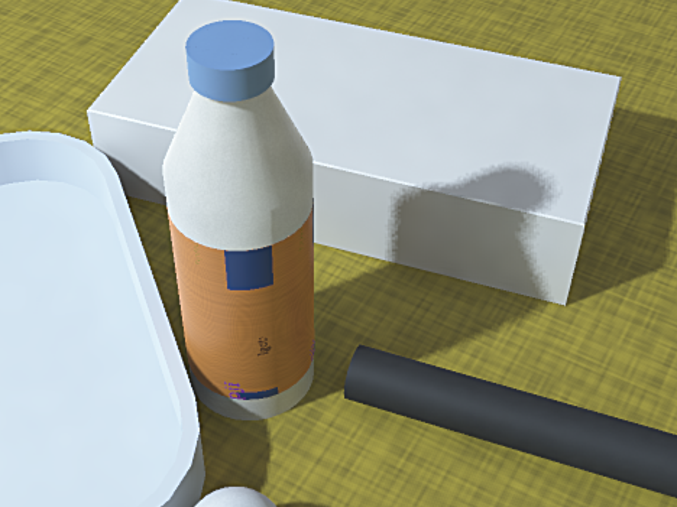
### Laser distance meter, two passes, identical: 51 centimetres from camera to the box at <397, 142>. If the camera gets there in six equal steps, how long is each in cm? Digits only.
8.5

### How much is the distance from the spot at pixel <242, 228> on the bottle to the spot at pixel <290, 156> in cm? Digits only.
3.1

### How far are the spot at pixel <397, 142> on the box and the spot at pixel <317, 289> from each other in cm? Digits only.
8.2

